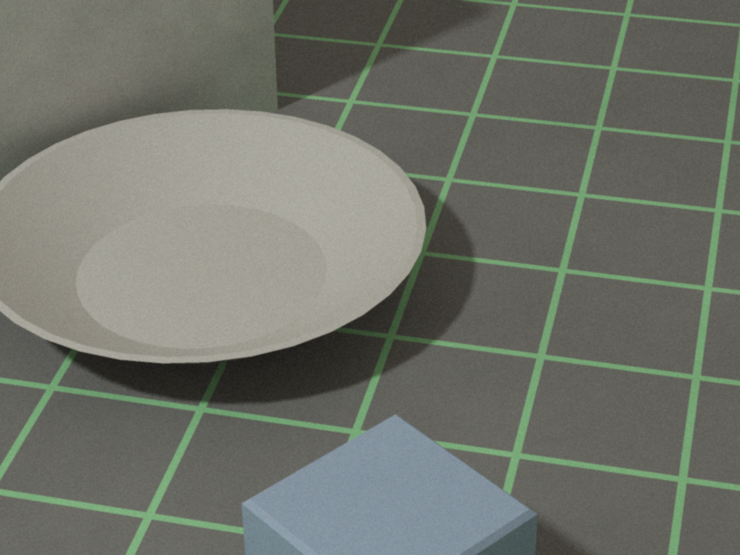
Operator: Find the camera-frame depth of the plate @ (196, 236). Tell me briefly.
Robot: Roughly 60.8 cm from the viewpoint.
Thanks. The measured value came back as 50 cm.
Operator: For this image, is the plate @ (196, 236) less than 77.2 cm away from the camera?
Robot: yes
